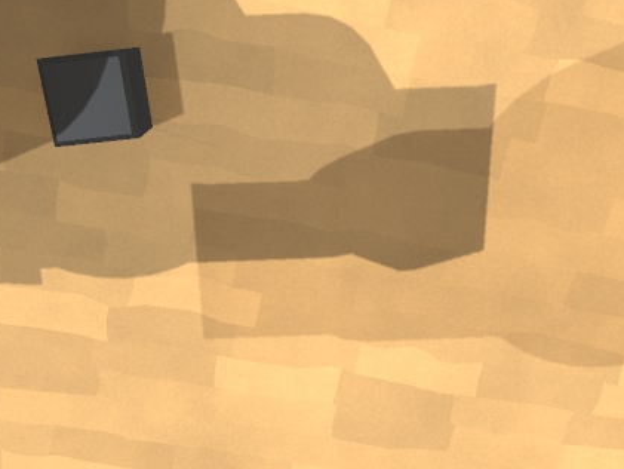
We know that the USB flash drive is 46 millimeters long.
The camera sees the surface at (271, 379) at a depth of 175 millimeters.
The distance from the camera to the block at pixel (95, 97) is 130 millimeters.
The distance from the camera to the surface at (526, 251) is 168 millimeters.
